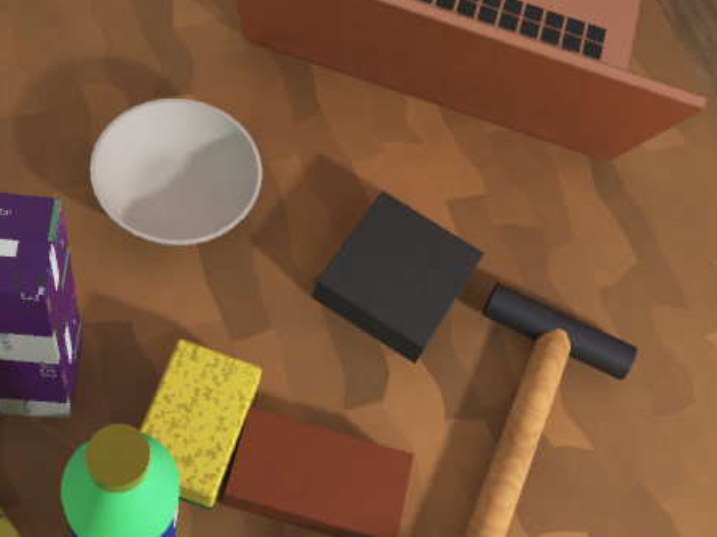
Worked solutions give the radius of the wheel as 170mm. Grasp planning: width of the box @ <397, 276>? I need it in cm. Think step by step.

Distance ~ 73.7 cm
Opposite edges: (345, 242), (450, 309)
Size in the image = sqrt((450 - 345)**2 + (309 - 242)**2) = 125 px
Focal length ~ 1030 px
True size = distance * size in the image / focal length = 73.7 * 125 / 1030 = 8.9 cm
